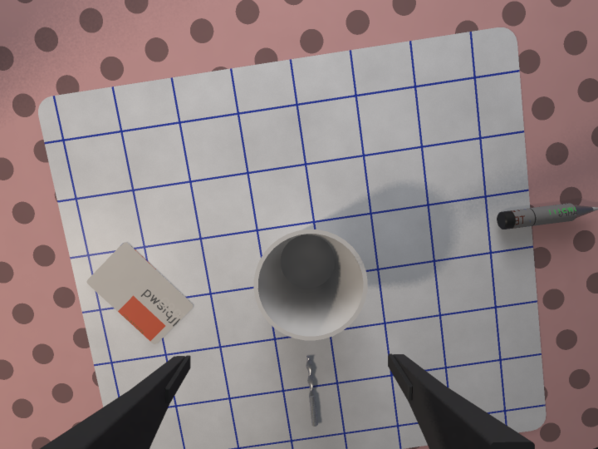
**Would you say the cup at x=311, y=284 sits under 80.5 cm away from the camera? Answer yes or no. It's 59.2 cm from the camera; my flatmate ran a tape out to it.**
yes

